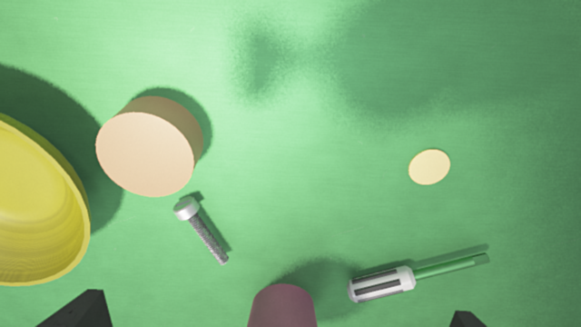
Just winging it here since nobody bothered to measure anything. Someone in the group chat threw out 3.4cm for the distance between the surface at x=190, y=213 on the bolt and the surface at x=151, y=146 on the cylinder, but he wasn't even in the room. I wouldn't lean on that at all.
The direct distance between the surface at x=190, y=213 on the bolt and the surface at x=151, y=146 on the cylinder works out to 5.3cm.
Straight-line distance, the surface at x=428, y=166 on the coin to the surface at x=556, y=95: 7.6cm.
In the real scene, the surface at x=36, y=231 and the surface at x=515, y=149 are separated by 30.7cm, point to point.
